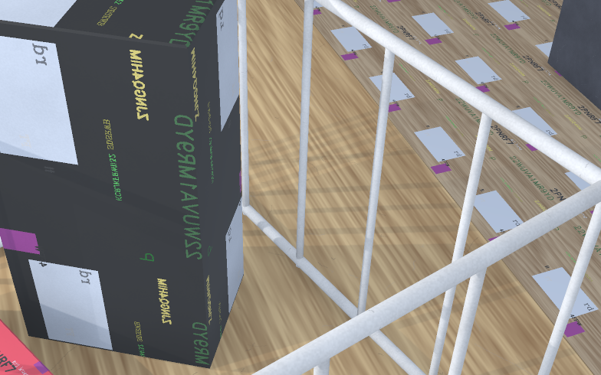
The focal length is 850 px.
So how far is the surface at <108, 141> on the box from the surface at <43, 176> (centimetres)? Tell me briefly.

About 3.7cm apart.

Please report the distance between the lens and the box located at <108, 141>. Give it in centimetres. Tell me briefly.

It's about 32.4cm away.

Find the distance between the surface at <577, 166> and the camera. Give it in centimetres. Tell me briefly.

Close to 26.4cm.

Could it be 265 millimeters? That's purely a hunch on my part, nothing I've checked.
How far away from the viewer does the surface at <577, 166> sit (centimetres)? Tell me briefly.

26.4cm, roughly.

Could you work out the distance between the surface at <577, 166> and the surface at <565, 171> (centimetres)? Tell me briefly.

About 143.5cm, straight-line.

